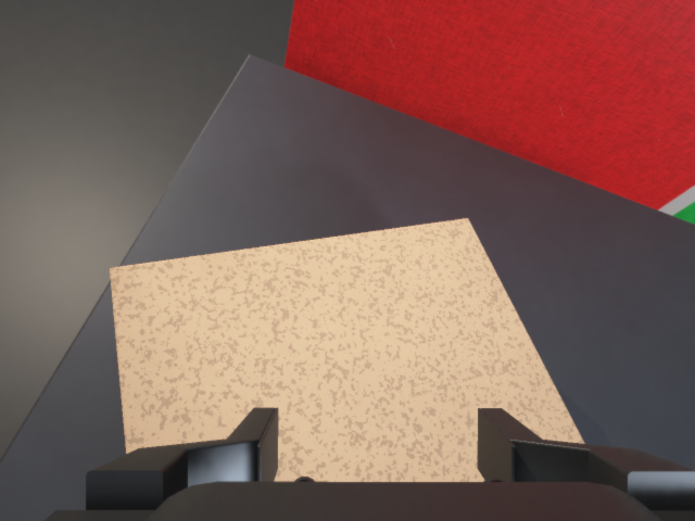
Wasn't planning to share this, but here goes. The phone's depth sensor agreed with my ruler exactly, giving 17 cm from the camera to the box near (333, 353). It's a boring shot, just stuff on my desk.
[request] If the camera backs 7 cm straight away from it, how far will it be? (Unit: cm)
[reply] 24
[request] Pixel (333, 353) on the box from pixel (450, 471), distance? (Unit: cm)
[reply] 6.2
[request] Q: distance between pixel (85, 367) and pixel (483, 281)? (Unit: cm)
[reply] 19.2
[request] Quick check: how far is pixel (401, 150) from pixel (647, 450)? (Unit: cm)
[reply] 25.1
